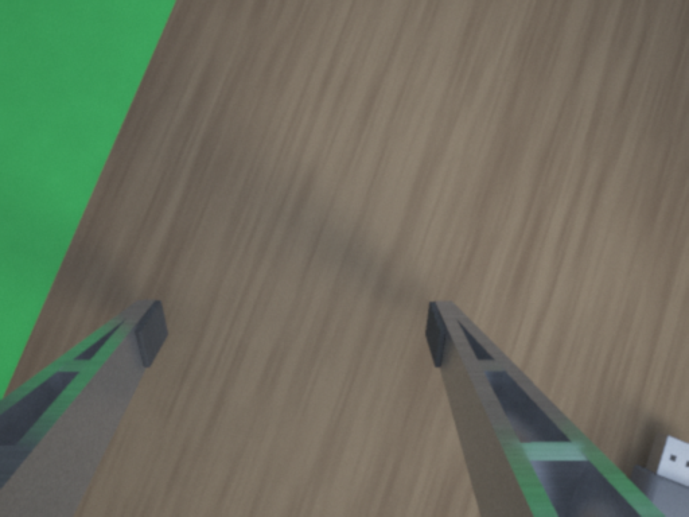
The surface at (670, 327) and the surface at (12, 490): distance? approx. 6.7 inches
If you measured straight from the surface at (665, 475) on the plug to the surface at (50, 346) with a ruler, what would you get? approx. 7.2 inches
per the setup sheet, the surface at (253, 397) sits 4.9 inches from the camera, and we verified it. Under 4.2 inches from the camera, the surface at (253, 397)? no
